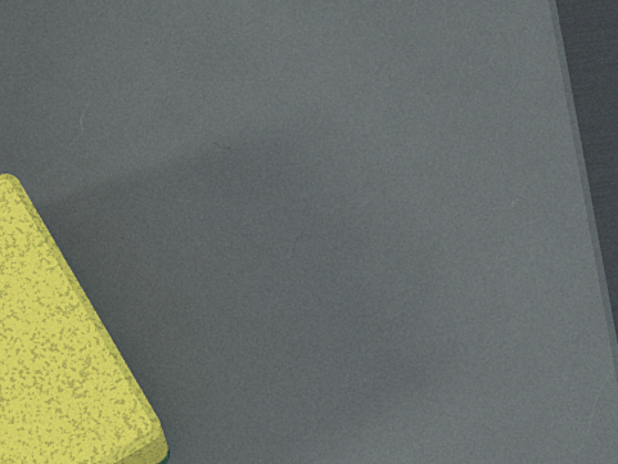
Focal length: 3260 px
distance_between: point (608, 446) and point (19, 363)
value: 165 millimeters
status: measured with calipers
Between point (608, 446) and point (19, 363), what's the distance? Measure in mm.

It comes to 165 millimeters.

